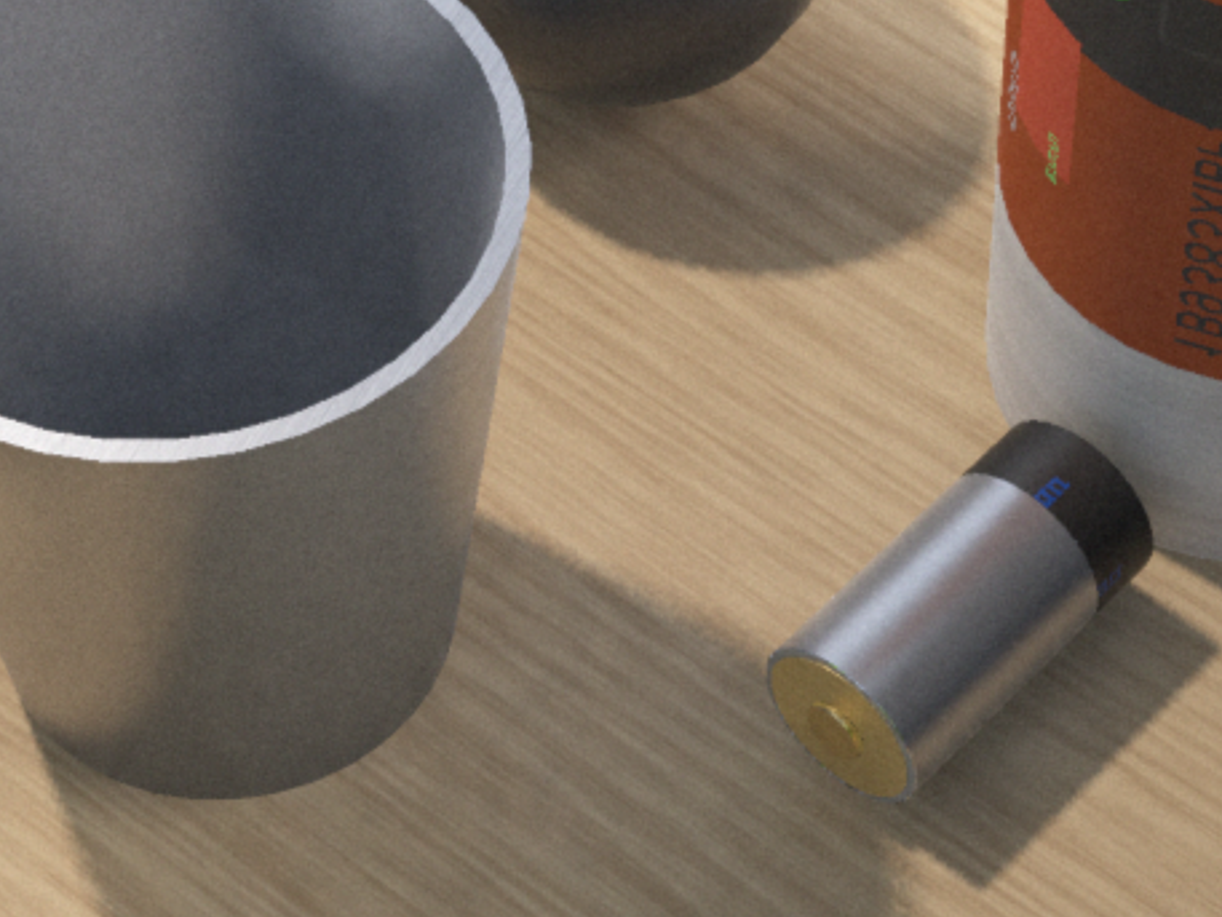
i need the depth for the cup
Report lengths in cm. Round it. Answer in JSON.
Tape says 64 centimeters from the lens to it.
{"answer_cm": 64}
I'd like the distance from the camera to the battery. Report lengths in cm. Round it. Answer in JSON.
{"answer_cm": 62}
